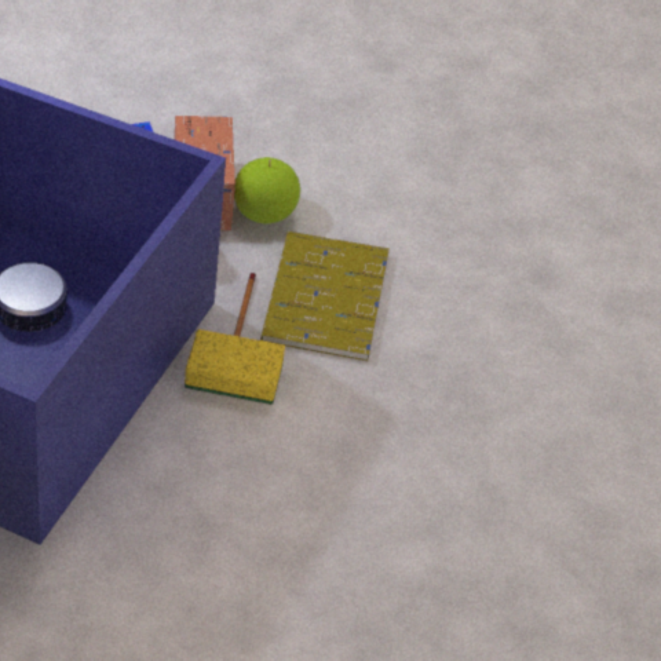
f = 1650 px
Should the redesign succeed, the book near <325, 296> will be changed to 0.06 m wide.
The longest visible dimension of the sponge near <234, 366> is 0.1 m.
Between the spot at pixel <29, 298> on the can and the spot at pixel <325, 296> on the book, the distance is 0.34 m.
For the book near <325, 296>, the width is 0.12 m.
